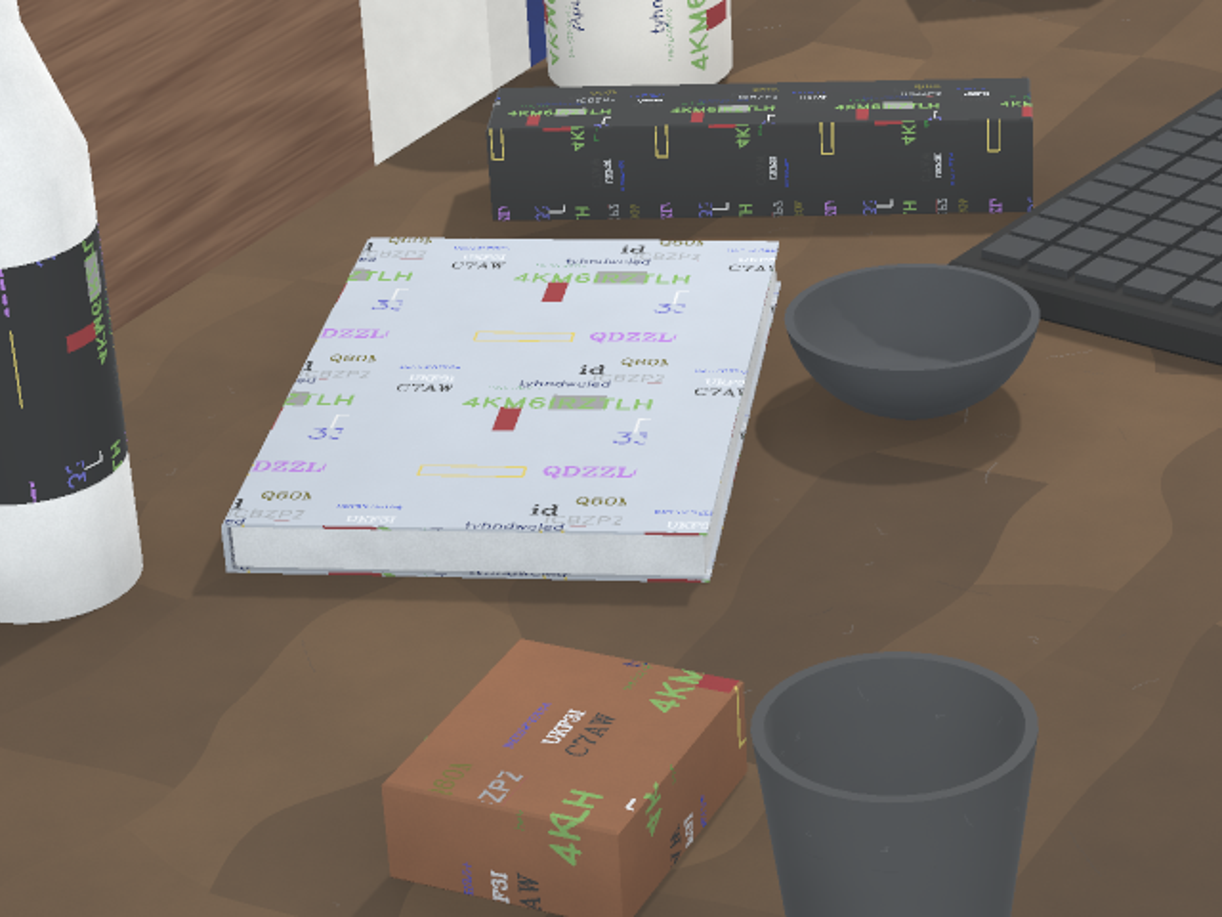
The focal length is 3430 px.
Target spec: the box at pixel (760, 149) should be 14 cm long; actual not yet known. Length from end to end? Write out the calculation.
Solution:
Distance from the camera: about 126.3 cm
Edges: (488, 154), (1032, 144)
Size in the image = sqrt((1032 - 488)^2 + (154 - 144)^2) = 544 px
Real size = distance from the camera * size in the image / focal length = 126.3 * 544 / 3430 = 20.0 cm
